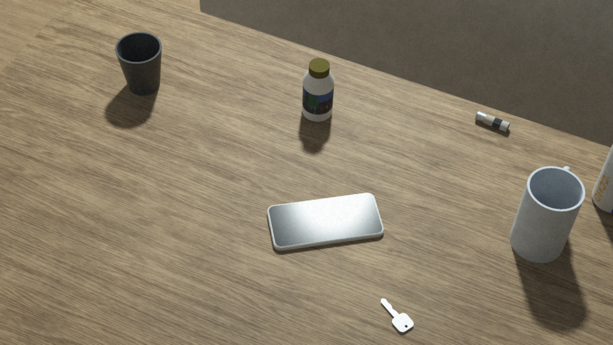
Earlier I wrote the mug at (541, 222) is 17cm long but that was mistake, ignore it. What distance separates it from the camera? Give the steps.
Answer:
Real size: about 13.1 cm
Edge pixels: (531, 261), (562, 168)
Apparent size = sqrt((562 - 531)^2 + (261 - 168)^2) = 98 px
Focal length: about 920 px
Depth = focal length * real size / apparent size = 920 * 13.1 / 98 = 123.0 cm
